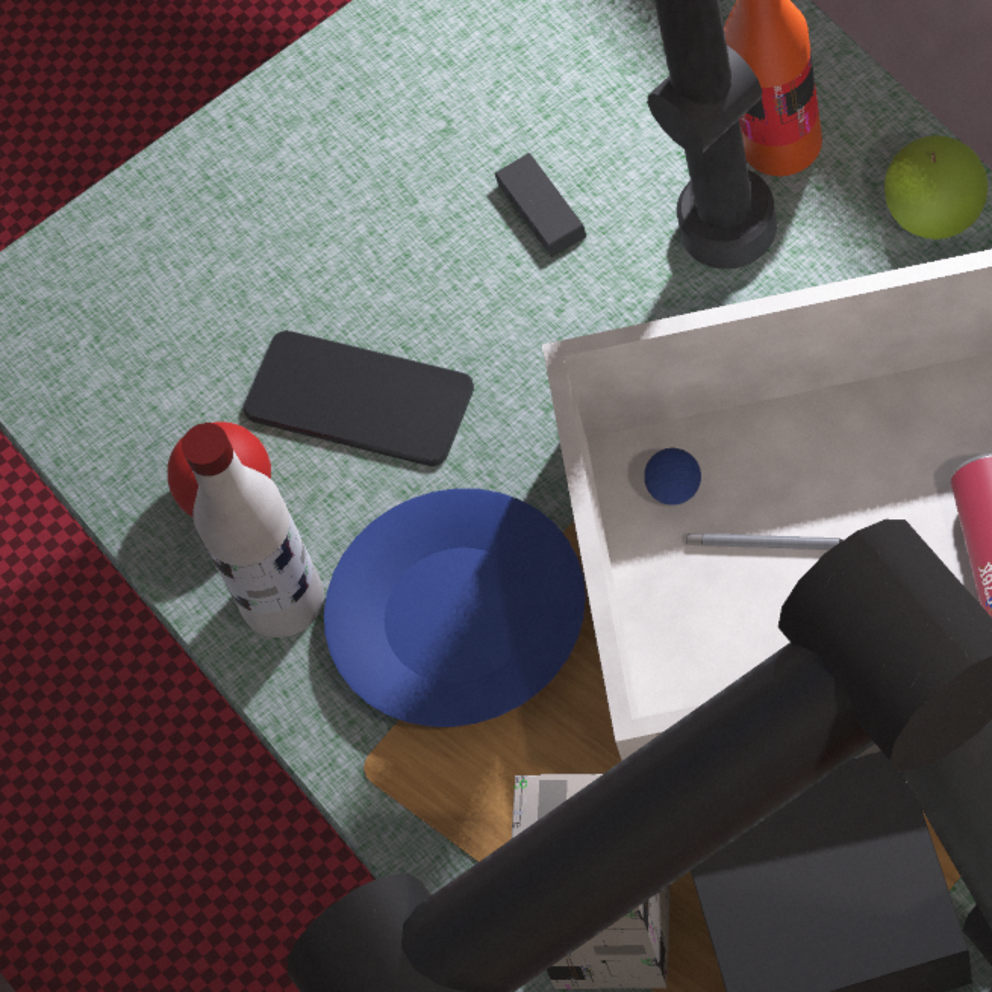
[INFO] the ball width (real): 0.04 m
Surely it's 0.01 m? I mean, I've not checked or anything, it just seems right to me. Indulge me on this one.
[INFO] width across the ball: 0.04 m
